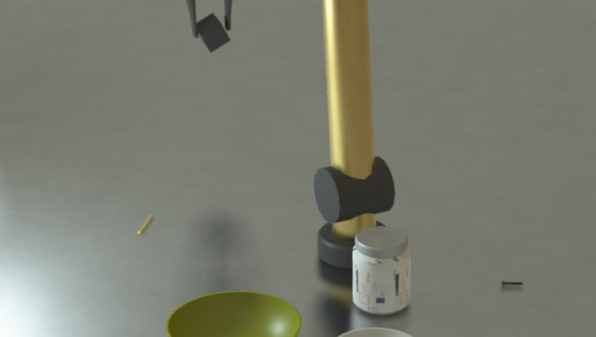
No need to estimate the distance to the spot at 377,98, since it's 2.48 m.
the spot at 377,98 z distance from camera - 2.48 m.
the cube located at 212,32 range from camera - 2.27 m.
